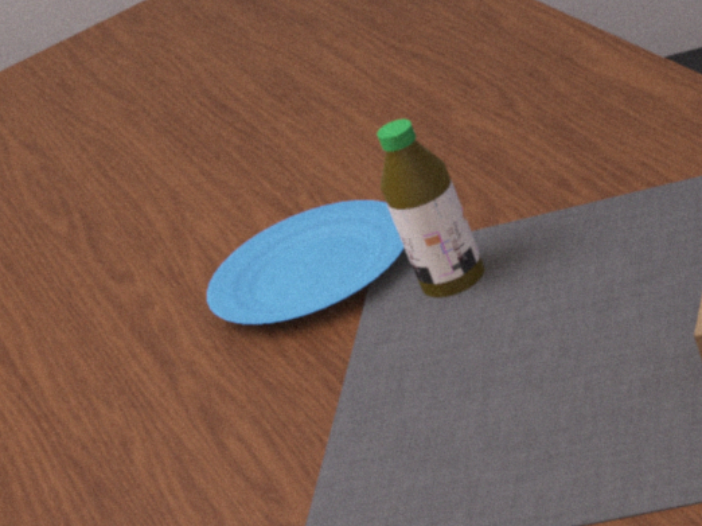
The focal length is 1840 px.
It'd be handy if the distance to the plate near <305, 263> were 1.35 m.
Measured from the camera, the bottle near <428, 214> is 1.54 m away.
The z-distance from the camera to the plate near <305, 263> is 1.72 m.
